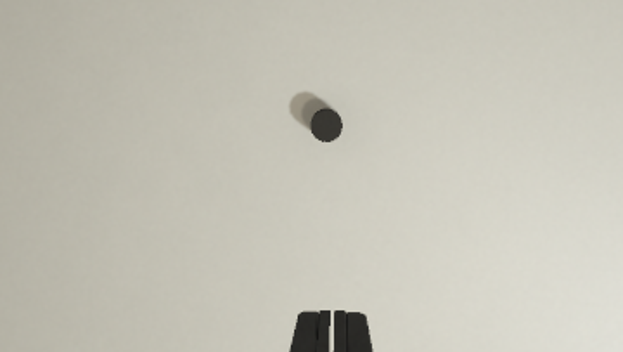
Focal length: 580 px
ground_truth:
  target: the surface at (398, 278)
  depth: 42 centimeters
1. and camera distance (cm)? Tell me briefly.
42 cm.
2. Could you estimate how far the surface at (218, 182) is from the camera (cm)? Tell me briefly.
It's 40.8 cm away.
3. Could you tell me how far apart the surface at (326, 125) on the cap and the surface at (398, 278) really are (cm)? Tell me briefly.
I get 12.5 cm.
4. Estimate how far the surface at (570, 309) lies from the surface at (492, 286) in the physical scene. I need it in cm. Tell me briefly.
Straight line: 6.1 cm.
